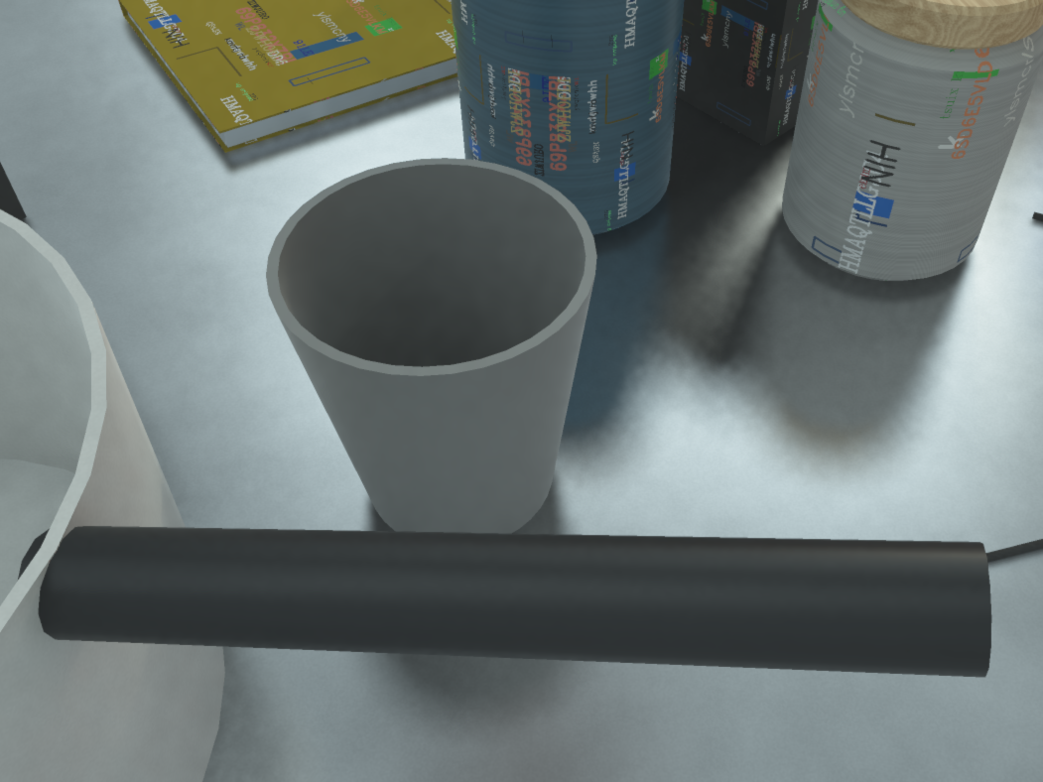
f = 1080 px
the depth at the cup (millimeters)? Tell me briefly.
348 mm or so.
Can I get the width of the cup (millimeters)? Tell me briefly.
My estimate is 80 mm.
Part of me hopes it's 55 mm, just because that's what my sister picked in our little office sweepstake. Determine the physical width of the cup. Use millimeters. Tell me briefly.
Approximately 80 mm.
